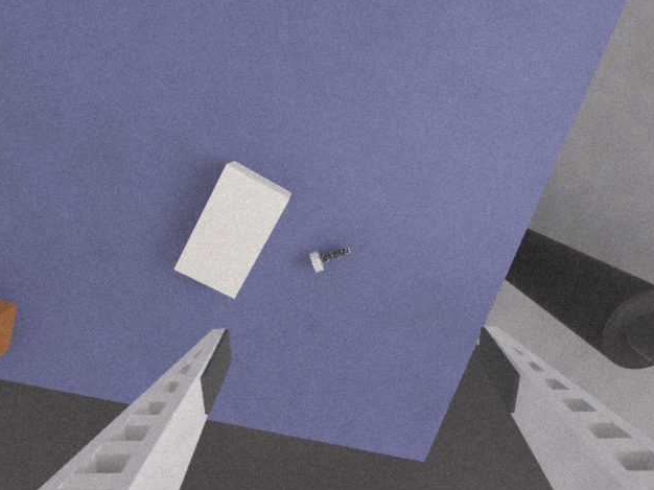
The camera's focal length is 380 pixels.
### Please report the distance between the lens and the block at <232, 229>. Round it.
approximately 0.32 m

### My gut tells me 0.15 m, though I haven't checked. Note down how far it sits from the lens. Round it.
approximately 0.32 m

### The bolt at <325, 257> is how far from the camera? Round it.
approximately 0.35 m

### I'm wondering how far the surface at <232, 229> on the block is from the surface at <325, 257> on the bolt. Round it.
approximately 0.09 m

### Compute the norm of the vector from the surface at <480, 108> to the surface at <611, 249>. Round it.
approximately 0.38 m

